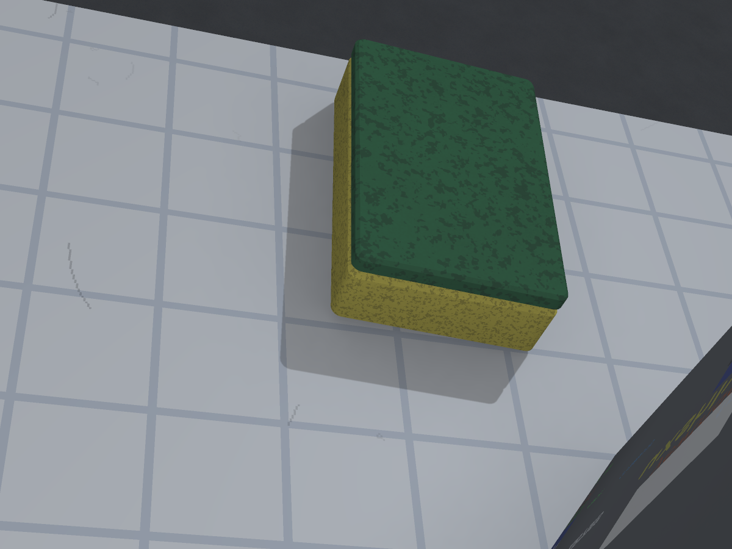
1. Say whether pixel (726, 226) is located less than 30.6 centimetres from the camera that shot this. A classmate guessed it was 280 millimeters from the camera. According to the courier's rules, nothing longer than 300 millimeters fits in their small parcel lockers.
no
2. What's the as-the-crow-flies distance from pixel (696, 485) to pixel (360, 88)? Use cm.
Measured in 3D, the distance from pixel (696, 485) to pixel (360, 88) is 20.5 centimetres.
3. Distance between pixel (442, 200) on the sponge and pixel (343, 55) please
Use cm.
The direct distance between pixel (442, 200) on the sponge and pixel (343, 55) works out to 114.5 centimetres.
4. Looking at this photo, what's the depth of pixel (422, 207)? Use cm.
Pixel (422, 207) has a depth from the camera of 29.8 centimetres.
